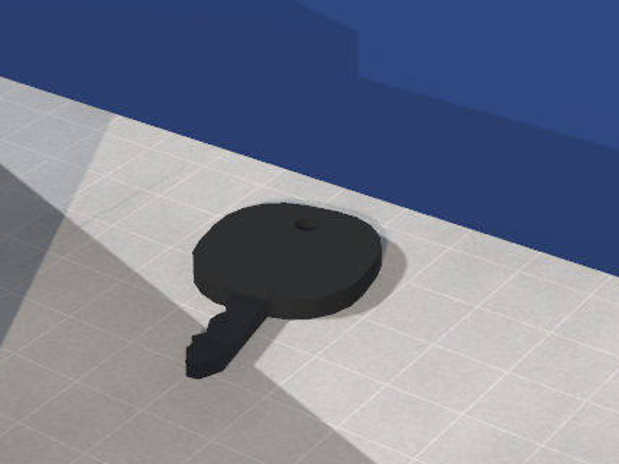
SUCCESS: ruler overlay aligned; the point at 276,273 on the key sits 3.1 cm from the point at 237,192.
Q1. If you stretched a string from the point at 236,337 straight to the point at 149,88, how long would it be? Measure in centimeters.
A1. approx. 56.8 cm

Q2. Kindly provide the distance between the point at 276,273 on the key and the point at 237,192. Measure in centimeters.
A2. 3.1 cm

